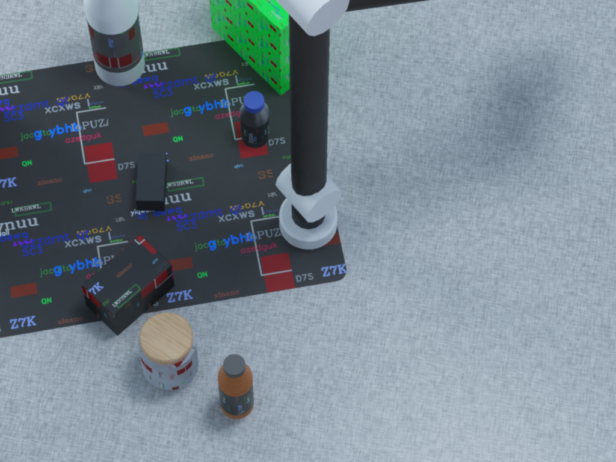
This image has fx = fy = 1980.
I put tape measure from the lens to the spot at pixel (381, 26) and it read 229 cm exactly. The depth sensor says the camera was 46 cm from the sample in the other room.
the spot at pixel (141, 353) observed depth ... 204 cm
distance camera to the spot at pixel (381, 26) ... 229 cm
